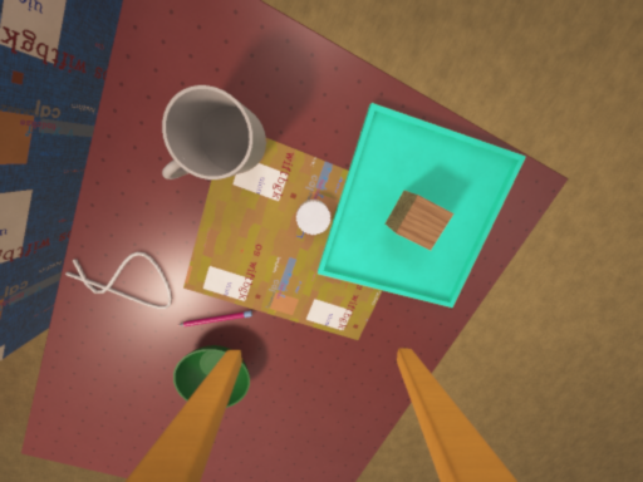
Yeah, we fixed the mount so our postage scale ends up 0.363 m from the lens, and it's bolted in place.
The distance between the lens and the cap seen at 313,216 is 0.388 m.
